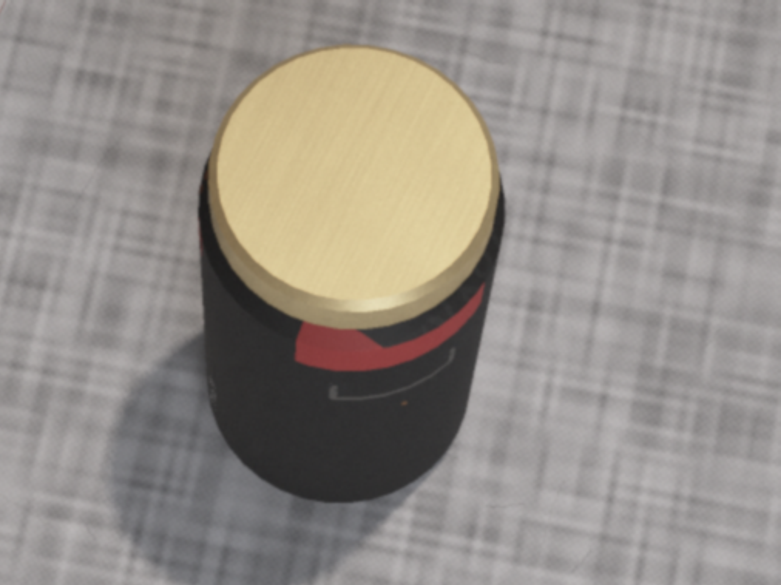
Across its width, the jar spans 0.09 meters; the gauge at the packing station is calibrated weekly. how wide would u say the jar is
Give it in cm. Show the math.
Actual size = 9.0 cm, as given
There's nothing to calculate: the width is 9.0 cm.
